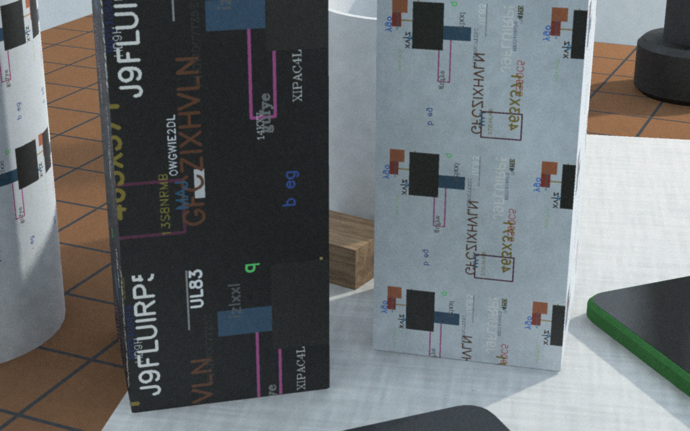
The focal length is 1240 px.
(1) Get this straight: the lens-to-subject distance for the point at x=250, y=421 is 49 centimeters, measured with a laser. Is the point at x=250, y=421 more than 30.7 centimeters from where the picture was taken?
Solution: yes
